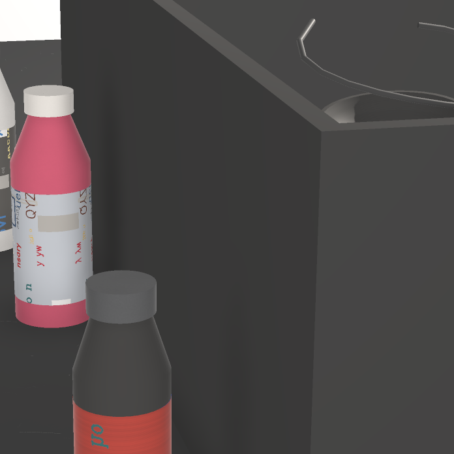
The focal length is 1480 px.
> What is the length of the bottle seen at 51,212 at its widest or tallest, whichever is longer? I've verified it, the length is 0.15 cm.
Roughly 0.15 meters. The 0.15 cm figure must have the wrong number or unit.
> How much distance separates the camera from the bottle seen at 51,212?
roughly 0.898 meters
